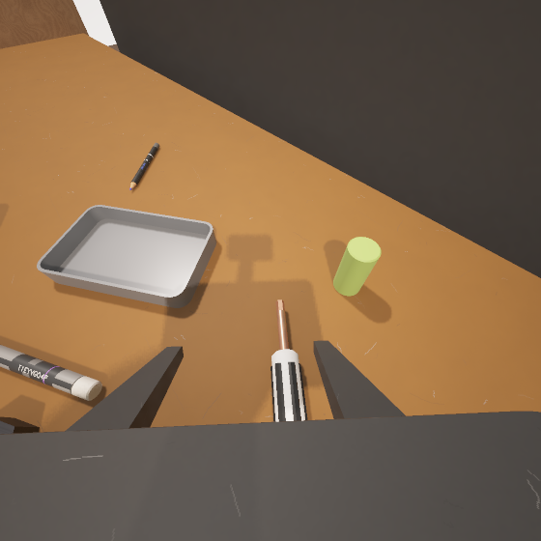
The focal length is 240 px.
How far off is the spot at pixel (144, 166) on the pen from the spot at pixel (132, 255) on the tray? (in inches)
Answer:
approx. 6.1 inches
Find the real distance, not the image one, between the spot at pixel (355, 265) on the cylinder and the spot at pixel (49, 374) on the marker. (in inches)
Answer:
approx. 9.6 inches
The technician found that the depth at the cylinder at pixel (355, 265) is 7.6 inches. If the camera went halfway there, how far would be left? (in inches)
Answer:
3.8 inches
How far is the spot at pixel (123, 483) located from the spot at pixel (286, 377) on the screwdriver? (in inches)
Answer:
approx. 5.9 inches
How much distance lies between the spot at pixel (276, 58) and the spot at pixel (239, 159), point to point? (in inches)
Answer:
approx. 8.5 inches
